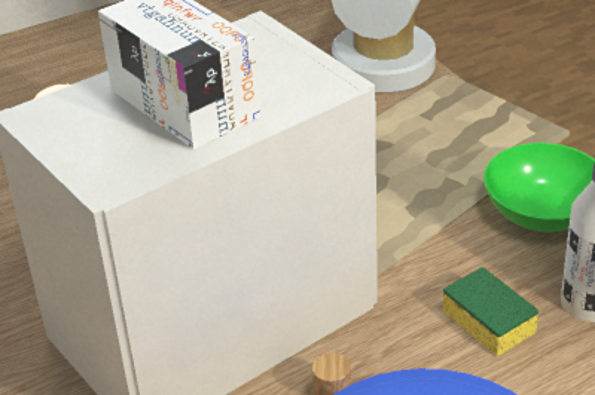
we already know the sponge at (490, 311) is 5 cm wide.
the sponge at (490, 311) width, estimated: 5 cm
